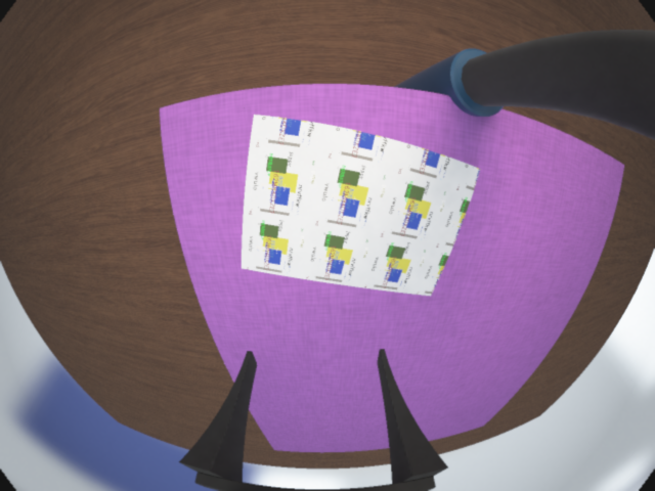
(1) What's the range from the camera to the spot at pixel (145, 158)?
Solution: 33.3 inches
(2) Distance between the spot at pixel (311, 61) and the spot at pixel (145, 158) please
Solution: 32 inches
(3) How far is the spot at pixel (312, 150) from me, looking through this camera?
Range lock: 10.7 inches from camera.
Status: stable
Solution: 10.7 inches
